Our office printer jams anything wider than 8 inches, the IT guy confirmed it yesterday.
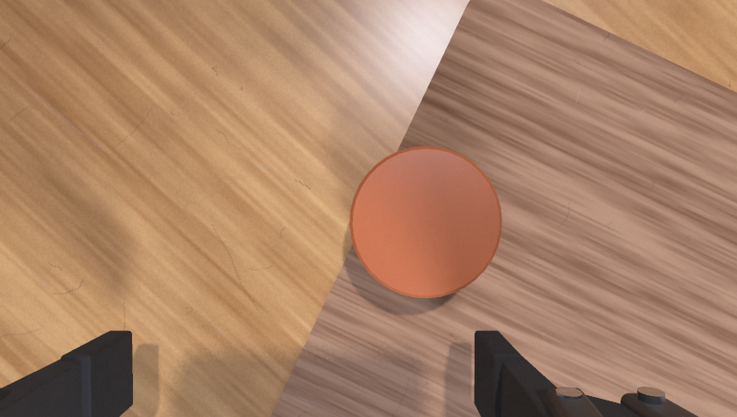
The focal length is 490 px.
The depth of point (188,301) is 6.6 inches.
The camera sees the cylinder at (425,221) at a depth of 5.4 inches.
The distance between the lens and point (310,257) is 6.6 inches.
